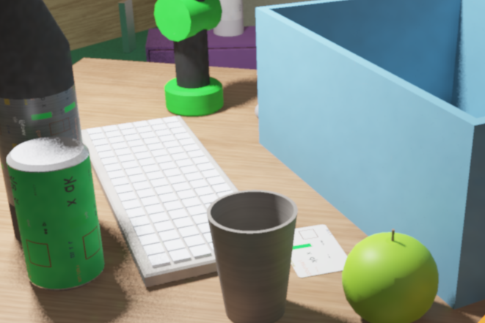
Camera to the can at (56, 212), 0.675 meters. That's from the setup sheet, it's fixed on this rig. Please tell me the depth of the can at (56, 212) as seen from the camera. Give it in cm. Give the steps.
Distance from the camera = 67.5 cm (your figure)
Answer: 67.5 cm
